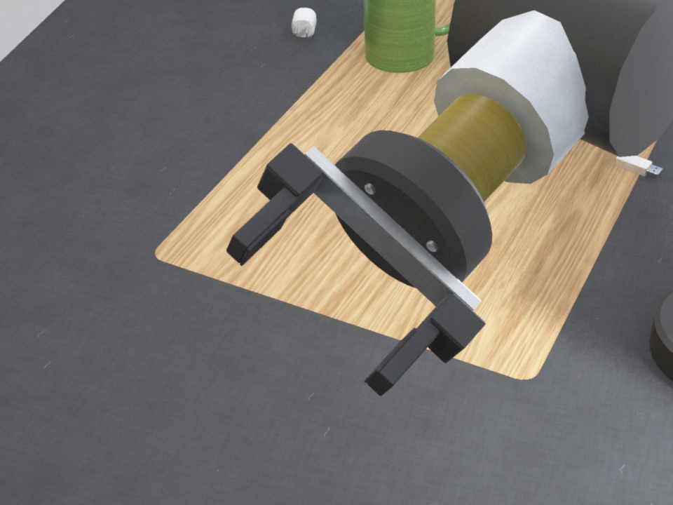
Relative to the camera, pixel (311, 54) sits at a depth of 130 cm.
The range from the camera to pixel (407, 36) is 124 cm.
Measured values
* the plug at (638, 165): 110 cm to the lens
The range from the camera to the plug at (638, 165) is 110 cm.
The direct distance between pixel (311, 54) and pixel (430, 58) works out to 14 cm.
